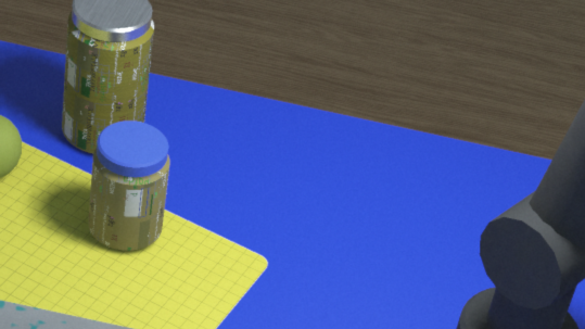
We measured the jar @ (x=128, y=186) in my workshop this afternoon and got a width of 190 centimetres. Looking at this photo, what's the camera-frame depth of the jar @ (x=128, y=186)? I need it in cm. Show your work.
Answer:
190 centimetres can't be right, so I'll go by the picture.
Actual size ≈ 6.6 cm
Edge pixels: (91, 181), (167, 189)
Size in pixels = √((167 − 91)² + (189 − 181)²) = 76 px
Focal length ≈ 1640 px
Distance = focal length × actual size / size in pixels = 1640 × 6.6 / 76 = 142.4 cm
